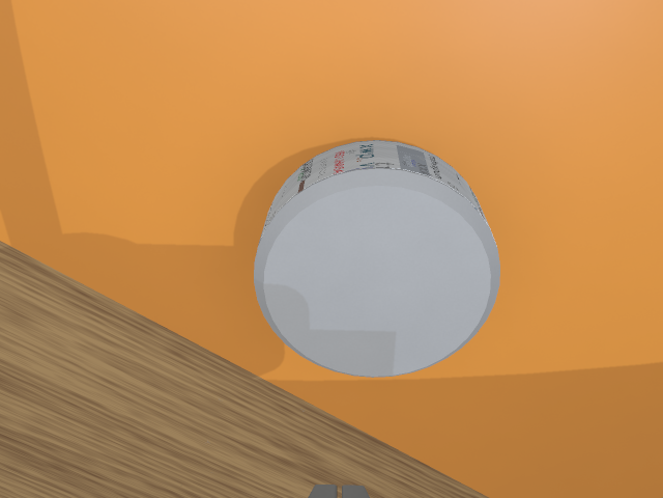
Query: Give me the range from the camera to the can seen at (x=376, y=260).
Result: 192 millimeters
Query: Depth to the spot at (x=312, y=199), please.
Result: 183 millimeters
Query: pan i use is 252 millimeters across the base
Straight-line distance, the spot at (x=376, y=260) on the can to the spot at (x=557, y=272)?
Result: 86 millimeters
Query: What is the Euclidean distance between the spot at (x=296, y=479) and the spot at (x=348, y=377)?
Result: 75 millimeters
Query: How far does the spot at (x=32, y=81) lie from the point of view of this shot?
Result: 202 millimeters
